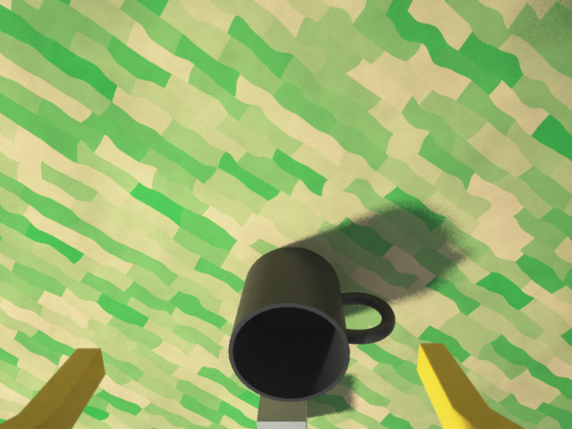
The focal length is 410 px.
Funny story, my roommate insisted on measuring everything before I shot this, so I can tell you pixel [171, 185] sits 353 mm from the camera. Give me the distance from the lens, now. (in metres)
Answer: 0.353m
